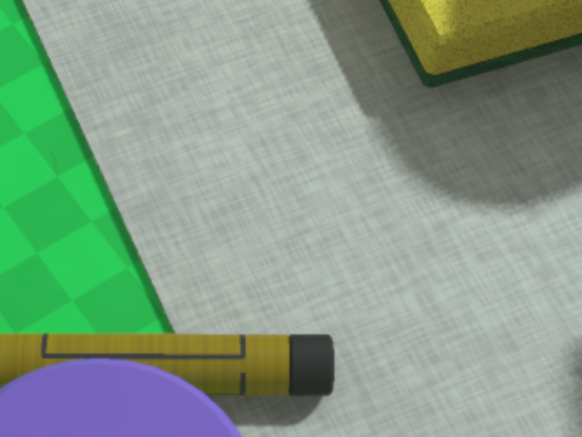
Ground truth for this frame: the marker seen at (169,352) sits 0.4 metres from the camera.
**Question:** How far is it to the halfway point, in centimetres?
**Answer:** 20 cm

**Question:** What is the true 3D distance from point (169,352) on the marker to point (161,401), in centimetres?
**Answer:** 10.9 cm

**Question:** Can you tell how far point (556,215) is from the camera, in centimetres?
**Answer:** 45 cm

